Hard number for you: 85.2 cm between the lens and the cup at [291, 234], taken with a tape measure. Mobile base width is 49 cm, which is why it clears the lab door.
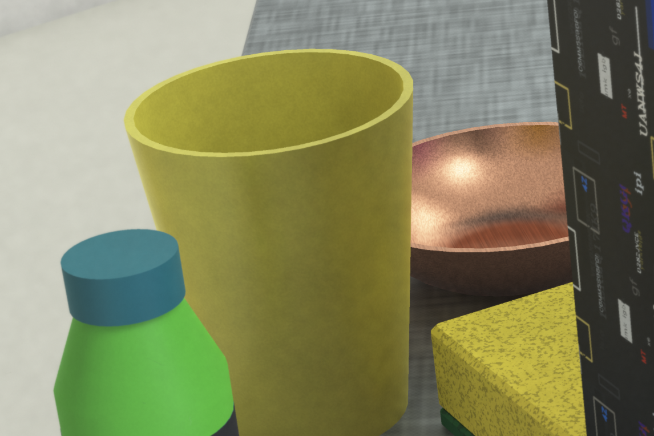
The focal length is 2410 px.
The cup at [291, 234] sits 85.2 cm from the camera.
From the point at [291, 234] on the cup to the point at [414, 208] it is 21.6 cm.
